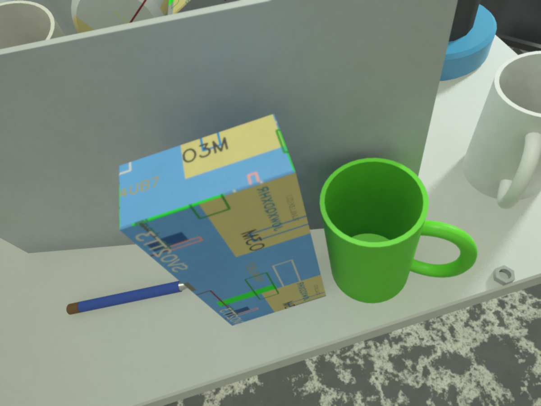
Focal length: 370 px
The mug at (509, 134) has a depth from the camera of 268 mm.
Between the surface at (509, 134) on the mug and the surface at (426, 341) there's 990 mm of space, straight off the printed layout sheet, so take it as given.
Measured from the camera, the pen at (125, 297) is 337 mm away.
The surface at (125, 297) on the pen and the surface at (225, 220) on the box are 207 mm apart.
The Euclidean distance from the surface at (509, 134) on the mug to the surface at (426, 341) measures 990 mm.
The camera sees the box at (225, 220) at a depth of 181 mm.
